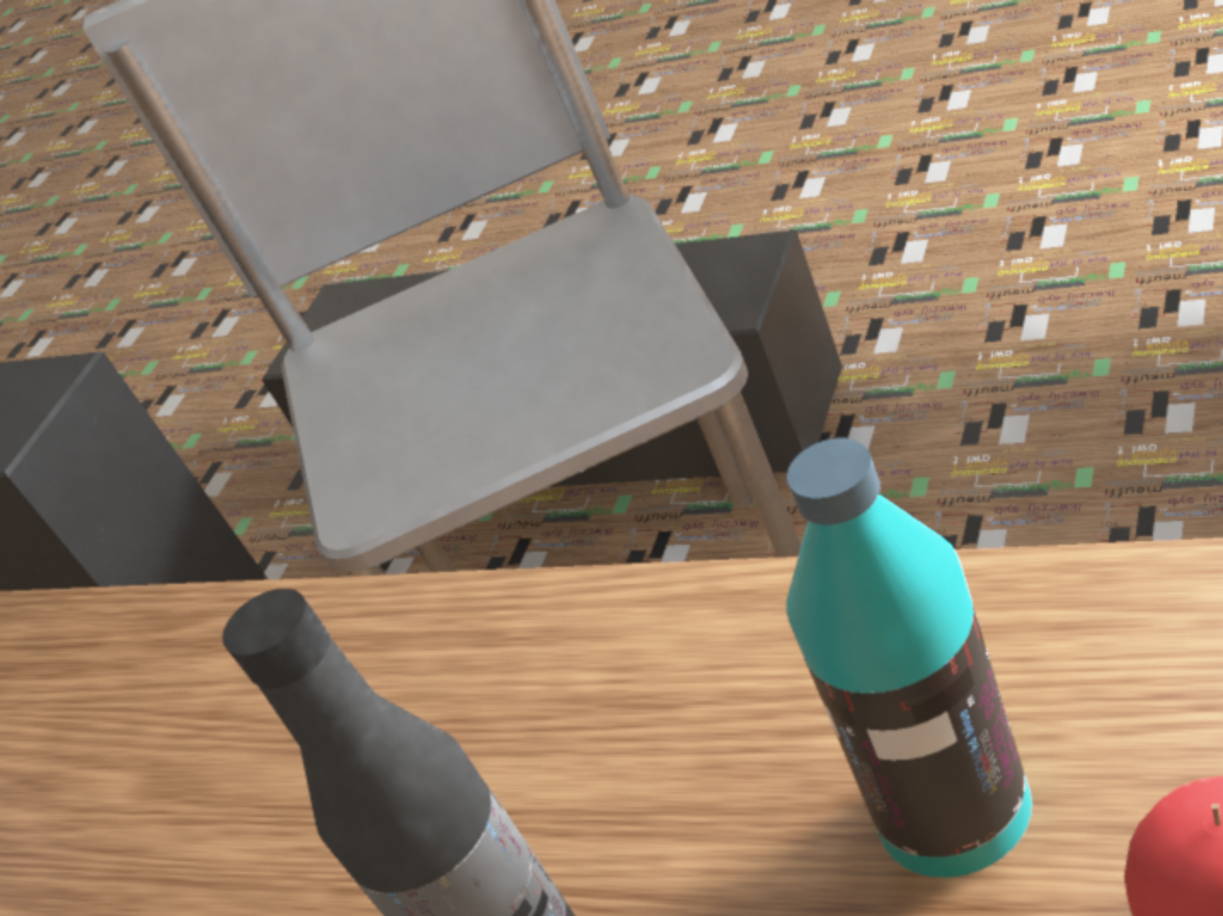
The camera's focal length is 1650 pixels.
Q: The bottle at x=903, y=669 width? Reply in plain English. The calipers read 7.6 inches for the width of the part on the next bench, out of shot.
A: The width of the bottle at x=903, y=669 is 2.5 inches.
